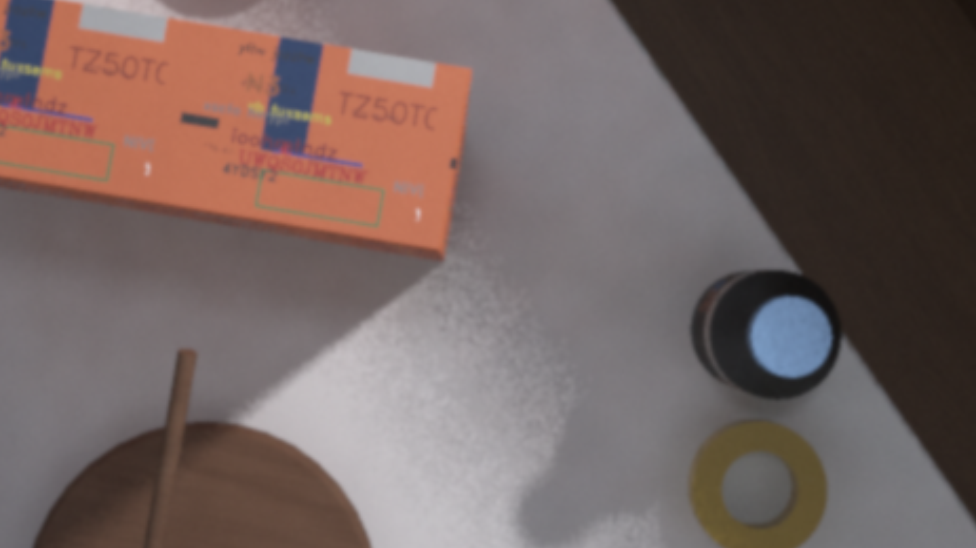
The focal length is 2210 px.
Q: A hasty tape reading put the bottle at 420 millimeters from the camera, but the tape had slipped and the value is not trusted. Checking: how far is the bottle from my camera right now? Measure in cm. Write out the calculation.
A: Real size ~ 4.9 cm
Endpoints: (766, 270), (766, 397)
Apparent size = 397 - 270 = 127 px
Distance = focal length * real size / apparent size = 2210 * 4.9 / 127 = 85.3 cm
